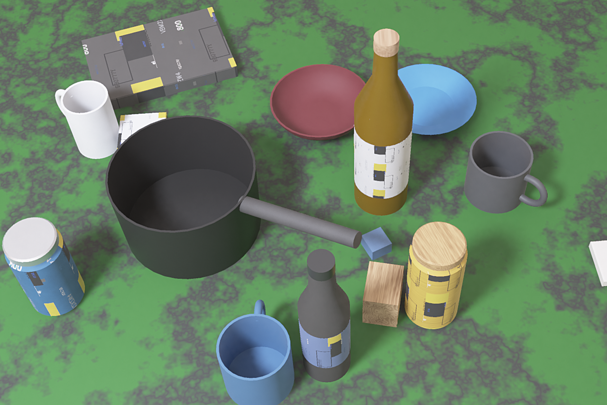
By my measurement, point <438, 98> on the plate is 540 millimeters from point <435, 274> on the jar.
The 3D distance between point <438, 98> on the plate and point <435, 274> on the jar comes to 540 millimeters.
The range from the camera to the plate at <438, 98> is 1693 millimeters.
